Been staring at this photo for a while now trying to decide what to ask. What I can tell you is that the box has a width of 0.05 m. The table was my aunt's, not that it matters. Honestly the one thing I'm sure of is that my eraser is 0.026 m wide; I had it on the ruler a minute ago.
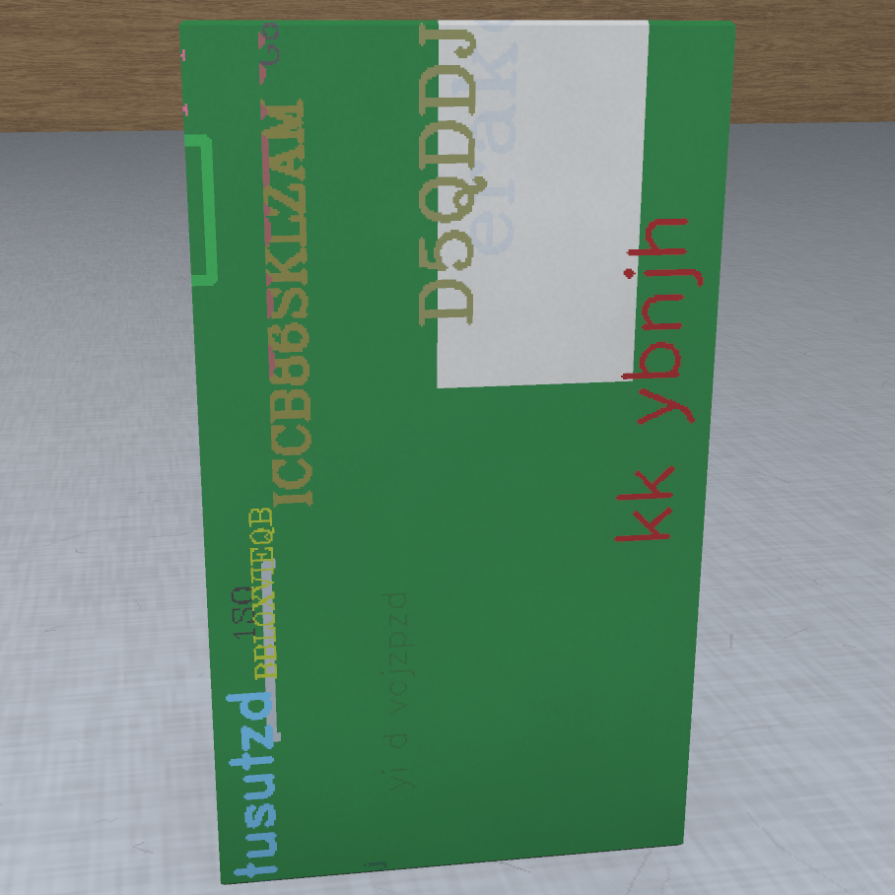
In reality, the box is 0.05 m wide.
